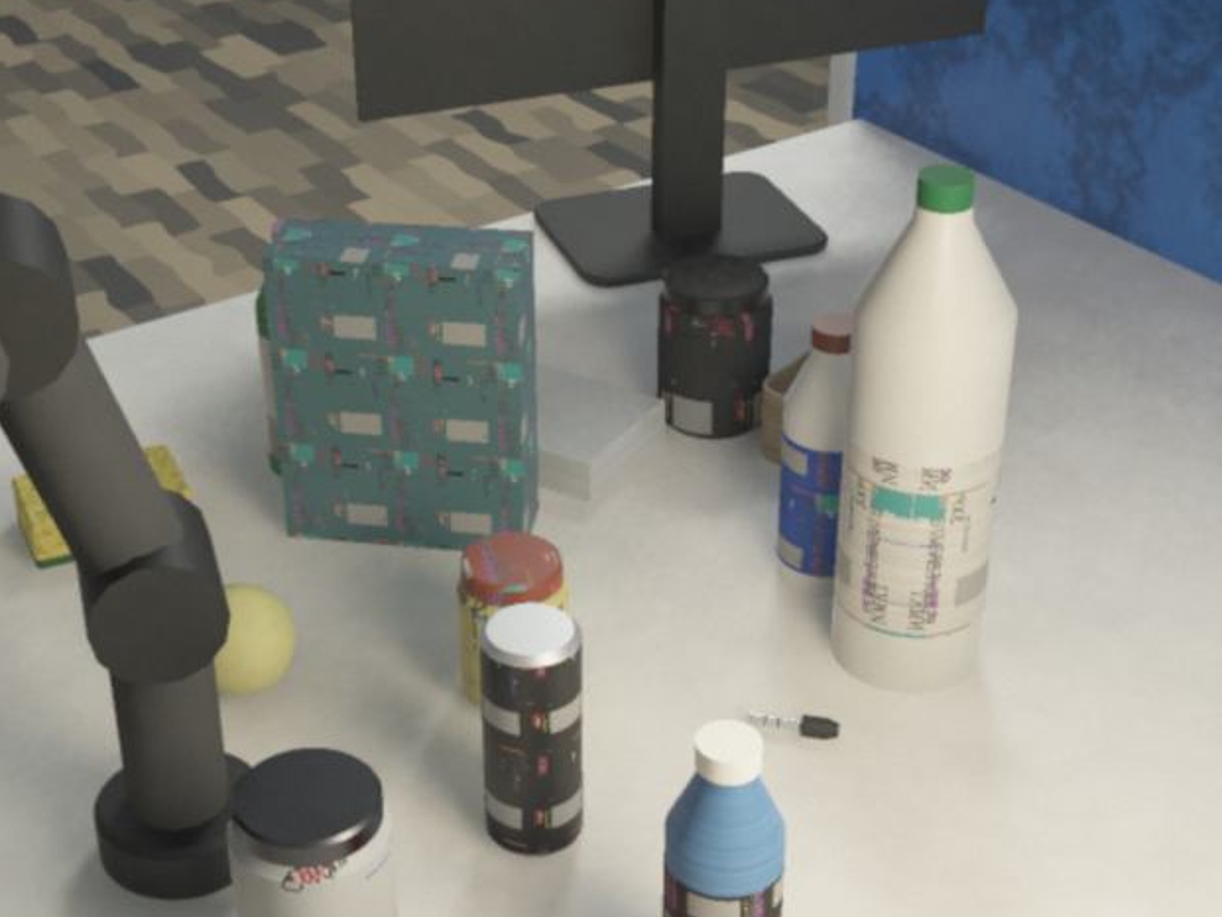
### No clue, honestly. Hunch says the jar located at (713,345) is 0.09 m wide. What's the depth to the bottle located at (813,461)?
The camera is 1.25 m from the bottle located at (813,461).

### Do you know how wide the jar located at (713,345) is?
Somewhere near 0.08 m.

